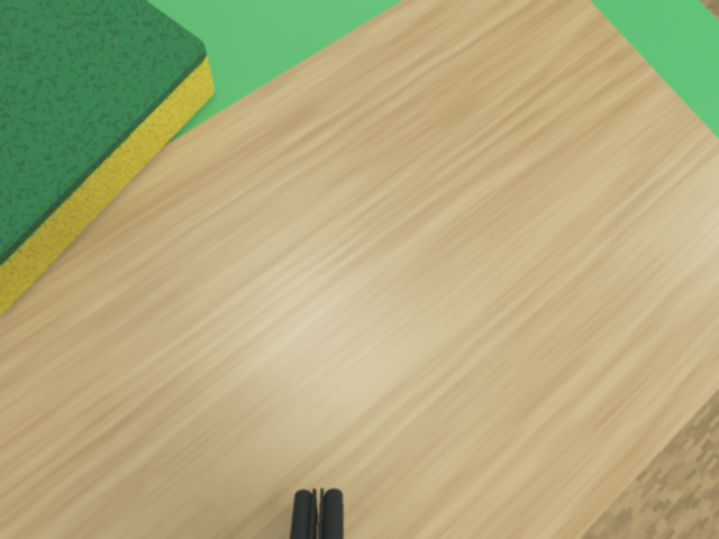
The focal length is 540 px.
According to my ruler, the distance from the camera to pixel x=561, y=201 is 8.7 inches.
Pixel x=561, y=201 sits 8.7 inches from the camera.
